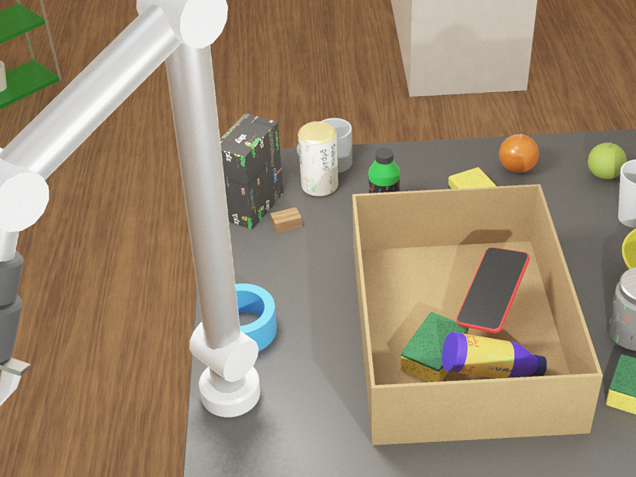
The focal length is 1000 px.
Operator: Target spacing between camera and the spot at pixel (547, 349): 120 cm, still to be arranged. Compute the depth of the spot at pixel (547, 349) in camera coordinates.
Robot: ~149 cm
